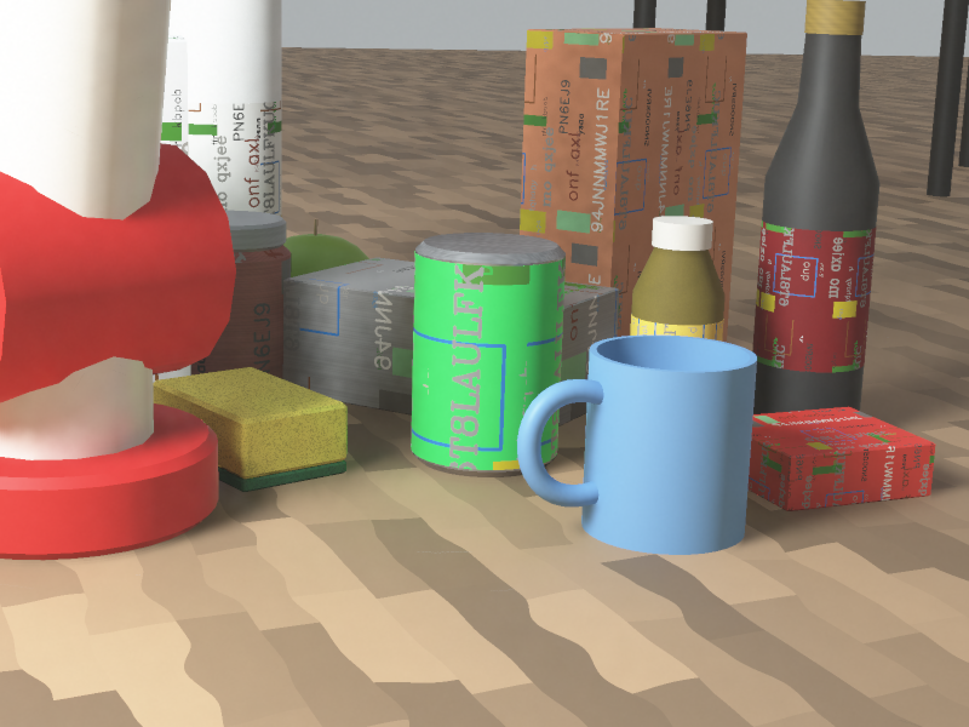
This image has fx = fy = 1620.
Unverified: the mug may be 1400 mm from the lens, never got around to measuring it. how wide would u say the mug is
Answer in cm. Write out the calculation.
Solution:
Depth ≈ 69.0 cm
Edges: (519, 434), (750, 450)
Apparent size = √((750 − 519)² + (450 − 434)²) = 232 px
Real size = depth × apparent size / focal length = 69.0 × 232 / 1620 = 9.9 cm
